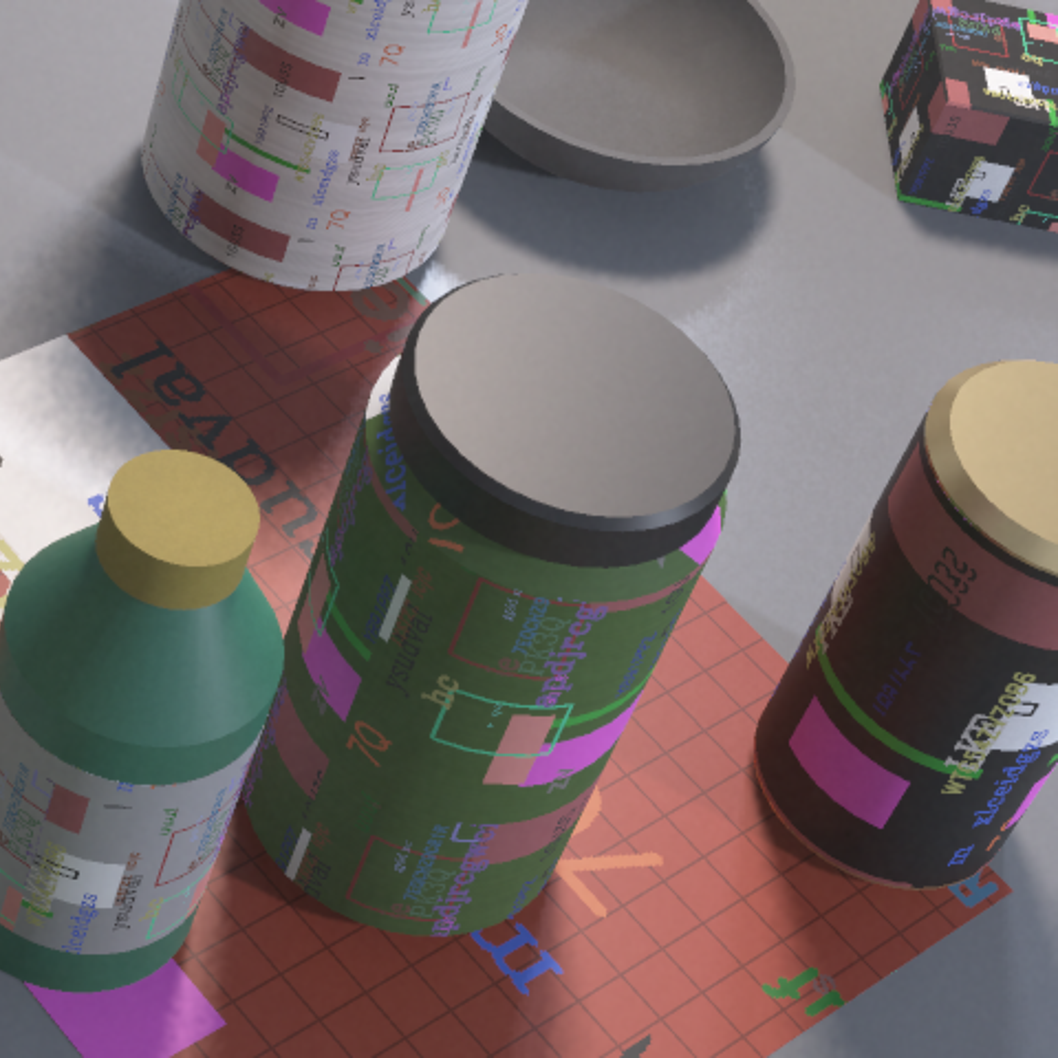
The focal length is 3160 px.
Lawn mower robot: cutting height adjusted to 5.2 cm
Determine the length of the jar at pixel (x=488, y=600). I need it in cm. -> 15.4
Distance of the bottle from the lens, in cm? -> 61.7
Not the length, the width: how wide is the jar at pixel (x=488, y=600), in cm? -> 7.4
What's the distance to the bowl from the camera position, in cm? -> 93.5
